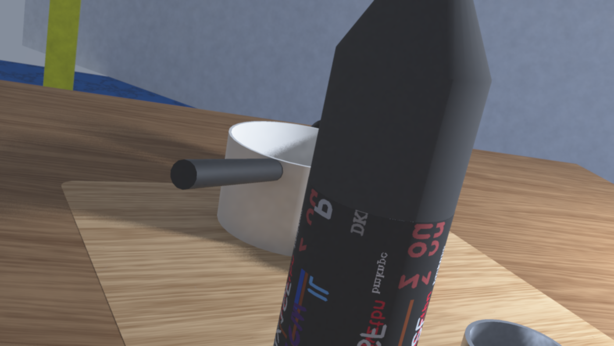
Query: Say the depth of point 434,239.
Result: Approximately 36 centimetres.
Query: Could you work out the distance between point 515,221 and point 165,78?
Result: Approximately 393.9 centimetres.
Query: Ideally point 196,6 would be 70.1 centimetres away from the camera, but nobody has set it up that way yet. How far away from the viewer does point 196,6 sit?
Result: Approximately 432.2 centimetres.
